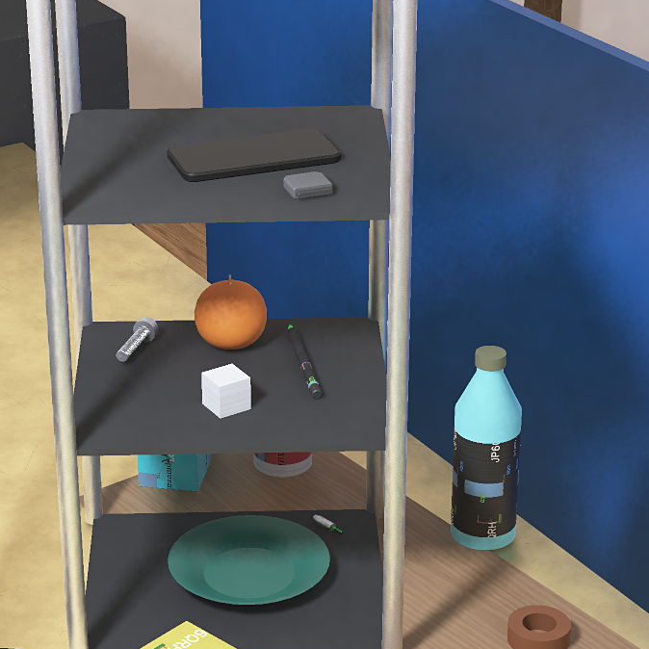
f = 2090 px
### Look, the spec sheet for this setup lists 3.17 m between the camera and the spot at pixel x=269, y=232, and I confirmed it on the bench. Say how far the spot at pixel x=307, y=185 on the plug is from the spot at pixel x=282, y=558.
As the crow flies, the spot at pixel x=307, y=185 on the plug to the spot at pixel x=282, y=558 is 0.47 m.

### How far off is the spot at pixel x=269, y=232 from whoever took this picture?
Relative to the camera, the spot at pixel x=269, y=232 sits at a depth of 3.17 m.

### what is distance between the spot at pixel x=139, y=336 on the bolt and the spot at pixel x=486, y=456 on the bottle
Measured point to point, the spot at pixel x=139, y=336 on the bolt and the spot at pixel x=486, y=456 on the bottle are 0.36 m apart.

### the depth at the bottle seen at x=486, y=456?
The range from the camera to the bottle seen at x=486, y=456 is 2.06 m.

